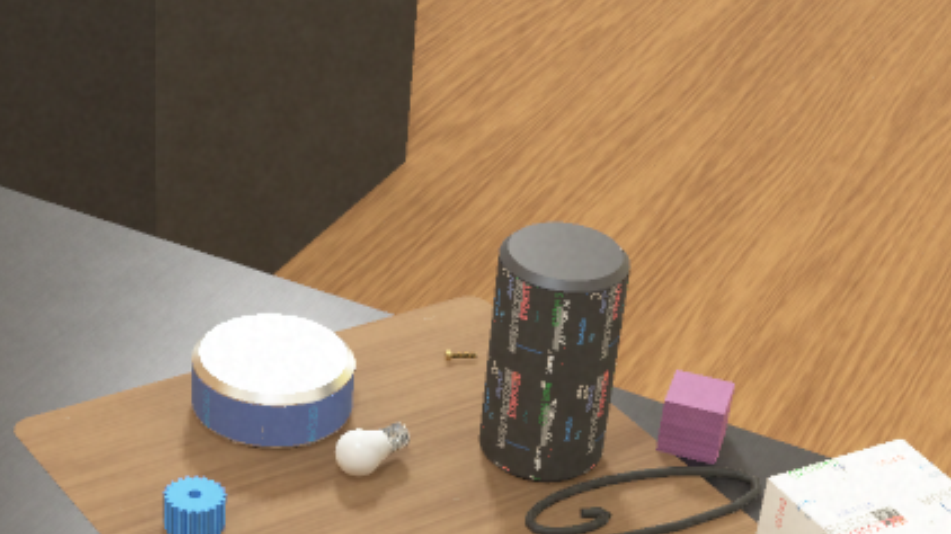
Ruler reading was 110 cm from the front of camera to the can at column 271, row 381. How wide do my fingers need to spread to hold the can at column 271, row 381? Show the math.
Distance = 110.0 cm (given)
Edge pixels: (192, 383), (352, 383)
Size in pixels = 352 − 192 = 160 px
Focal length ≈ 2070 px
Physical size = distance × size in pixels ÷ focal length = 110.0 × 160 ÷ 2070 = 8.5 cm
